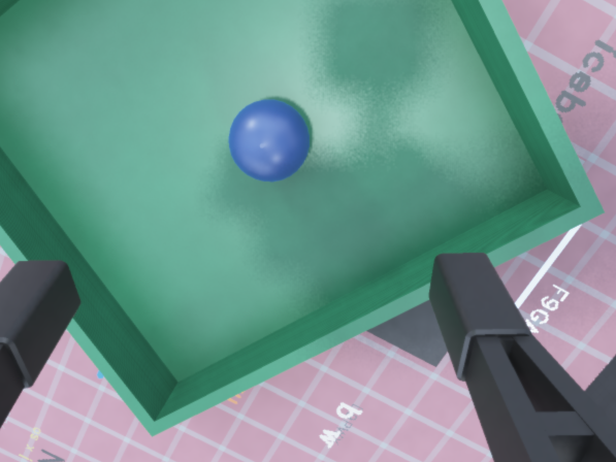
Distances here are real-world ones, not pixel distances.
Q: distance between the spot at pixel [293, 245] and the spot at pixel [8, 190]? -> 141 mm
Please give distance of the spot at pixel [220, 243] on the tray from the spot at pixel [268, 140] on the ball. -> I'd say 74 mm.
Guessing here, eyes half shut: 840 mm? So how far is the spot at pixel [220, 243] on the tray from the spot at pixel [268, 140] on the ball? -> That's roughly 74 mm.
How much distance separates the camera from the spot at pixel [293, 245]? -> Maybe 239 mm.
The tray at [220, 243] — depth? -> About 242 mm.
